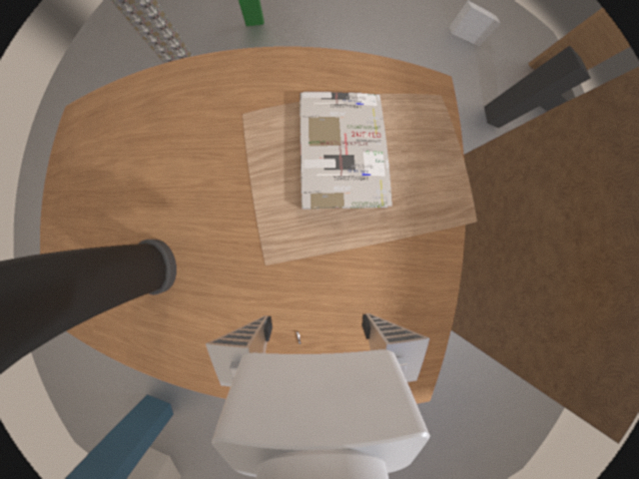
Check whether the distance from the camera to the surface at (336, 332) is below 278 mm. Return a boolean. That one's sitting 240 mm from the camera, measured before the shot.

true

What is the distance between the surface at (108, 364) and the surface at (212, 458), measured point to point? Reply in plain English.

I get 939 mm.

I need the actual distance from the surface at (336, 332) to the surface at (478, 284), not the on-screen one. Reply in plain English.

425 mm

